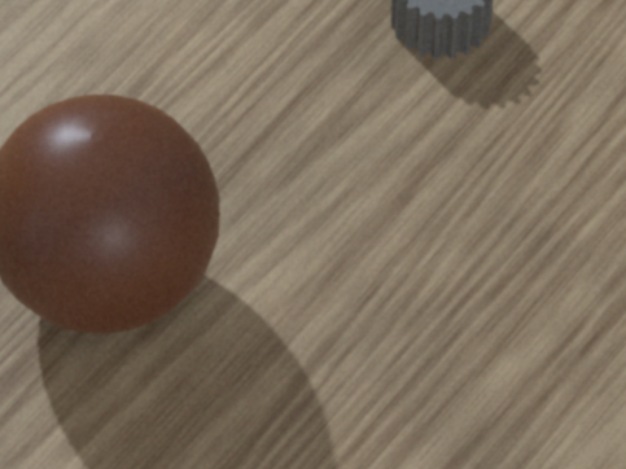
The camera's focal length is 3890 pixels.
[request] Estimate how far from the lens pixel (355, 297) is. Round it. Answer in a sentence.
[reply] The depth is 111 cm.
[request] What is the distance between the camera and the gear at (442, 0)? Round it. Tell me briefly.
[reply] Roughly 115 cm.
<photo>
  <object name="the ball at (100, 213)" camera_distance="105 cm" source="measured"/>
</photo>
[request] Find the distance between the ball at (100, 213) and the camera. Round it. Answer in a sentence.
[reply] It's 105 cm away.
